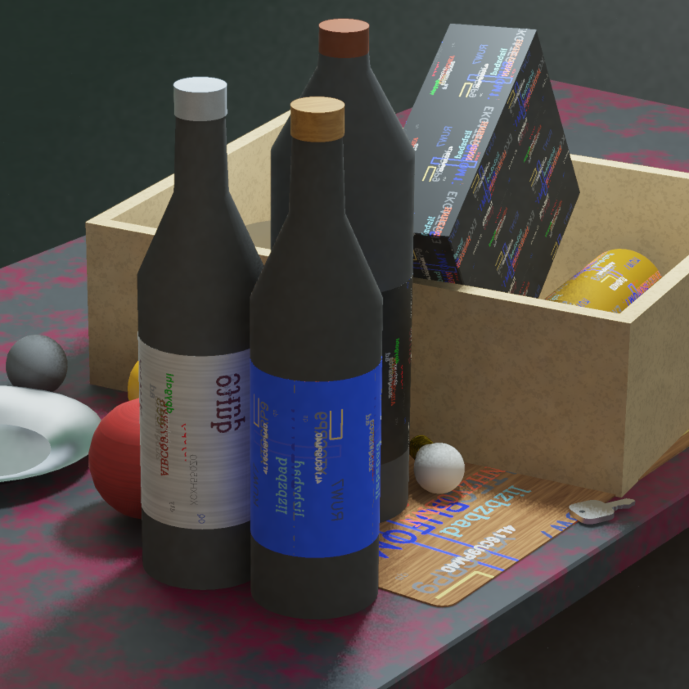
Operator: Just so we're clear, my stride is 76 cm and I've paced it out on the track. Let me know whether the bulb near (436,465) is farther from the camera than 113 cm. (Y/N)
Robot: Y.
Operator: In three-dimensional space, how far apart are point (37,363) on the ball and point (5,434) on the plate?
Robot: Approximately 7 cm.
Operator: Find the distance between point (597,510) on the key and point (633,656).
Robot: Approximately 133 cm.
